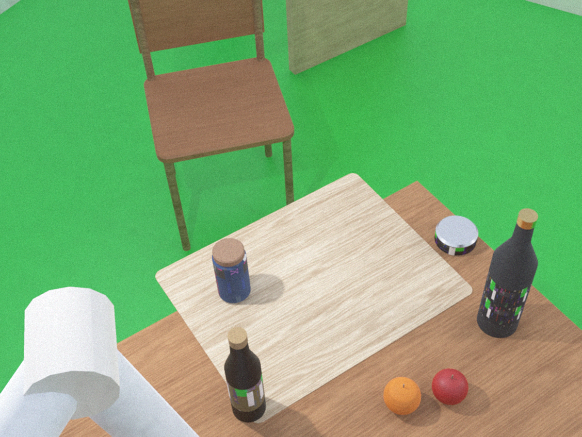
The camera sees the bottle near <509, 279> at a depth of 1.29 m.
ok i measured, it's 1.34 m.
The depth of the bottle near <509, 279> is 1.34 m.
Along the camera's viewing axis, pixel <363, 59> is 3.5 m out.
